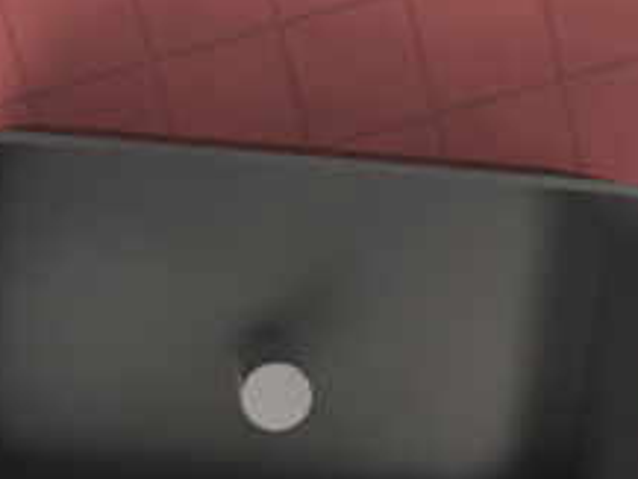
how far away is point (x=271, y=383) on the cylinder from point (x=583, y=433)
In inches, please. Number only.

5.8

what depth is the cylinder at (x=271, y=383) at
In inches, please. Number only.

14.6

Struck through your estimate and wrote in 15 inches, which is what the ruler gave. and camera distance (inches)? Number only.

15

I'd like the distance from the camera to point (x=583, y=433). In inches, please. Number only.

17.3

